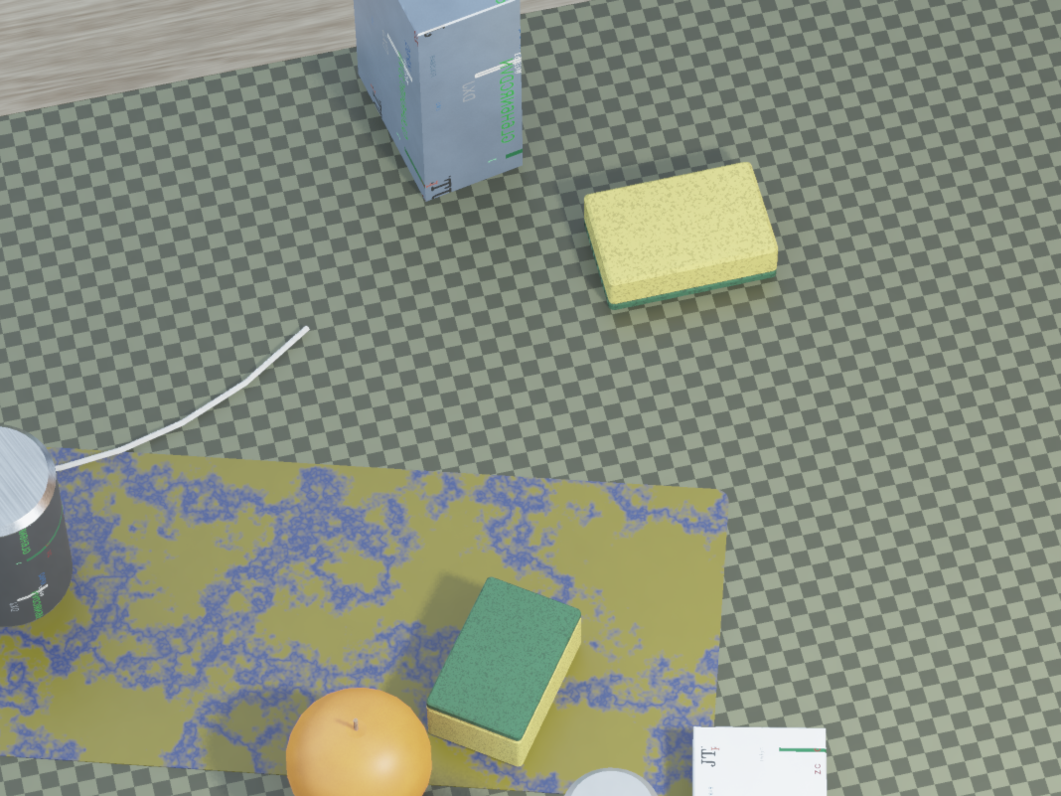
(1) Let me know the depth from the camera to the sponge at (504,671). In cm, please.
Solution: It's 267 cm away.
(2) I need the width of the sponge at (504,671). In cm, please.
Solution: Just about 6 cm.
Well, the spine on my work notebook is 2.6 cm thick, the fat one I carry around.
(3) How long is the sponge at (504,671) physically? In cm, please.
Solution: Roughly 10 cm.
